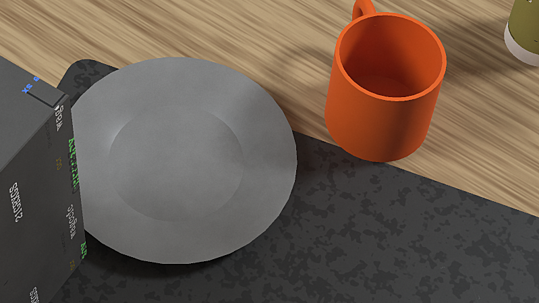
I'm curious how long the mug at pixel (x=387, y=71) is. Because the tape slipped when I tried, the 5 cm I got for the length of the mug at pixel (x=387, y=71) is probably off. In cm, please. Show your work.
Depth ≈ 89.8 cm
Opposite edges: (361, 158), (403, 14)
Span in the image = √((403 - 361)² + (158 - 14)²) = 150 px
Focal length ≈ 1200 px
True span = depth × span in the image / focal length = 89.8 × 150 / 1200 = 11.2 cm
